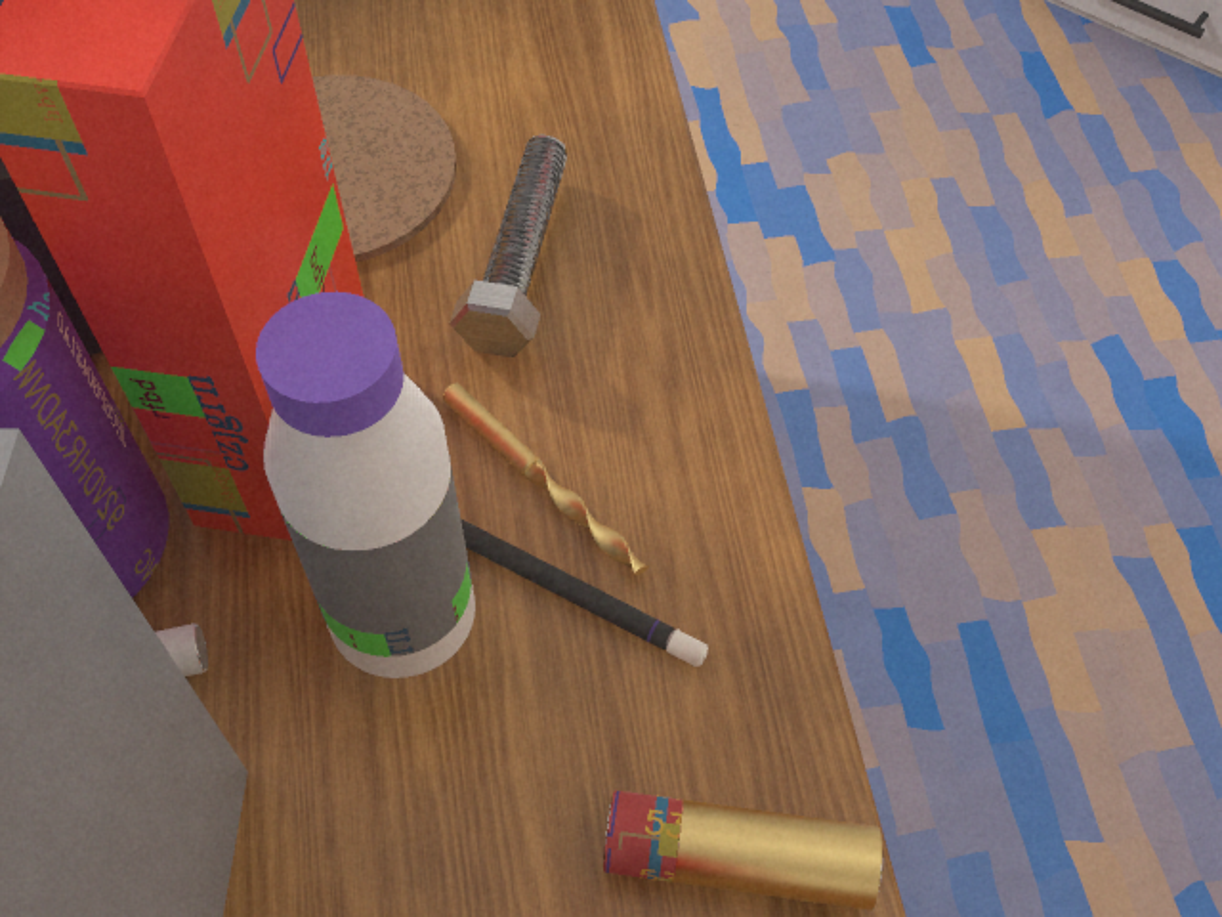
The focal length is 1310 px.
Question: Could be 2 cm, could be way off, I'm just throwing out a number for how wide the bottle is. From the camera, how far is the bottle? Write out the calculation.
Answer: Physical span ~ 4.1 cm
Edges: (284, 515), (448, 452)
Span in pixels = sqrt((448 - 284)**2 + (515 - 452)**2) = 176 px
Distance from the camera = focal length * physical span / span in pixels = 1310 * 4.1 / 176 = 30.5 cm
